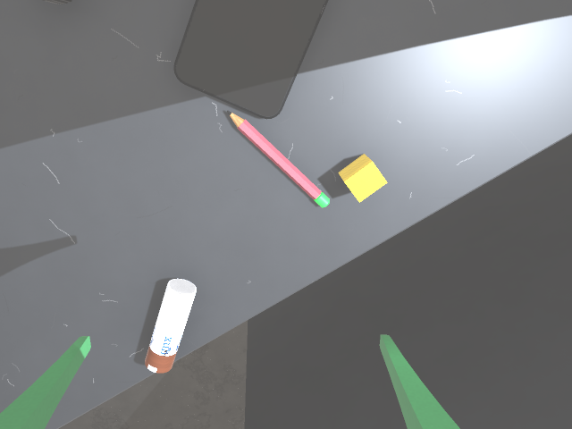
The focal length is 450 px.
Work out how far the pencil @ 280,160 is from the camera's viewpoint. 298 millimetres or so.
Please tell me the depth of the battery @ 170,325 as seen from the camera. Roughly 320 millimetres from the viewpoint.
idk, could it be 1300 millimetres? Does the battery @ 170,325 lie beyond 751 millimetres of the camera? No
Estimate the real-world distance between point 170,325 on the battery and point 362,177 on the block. ~170 millimetres
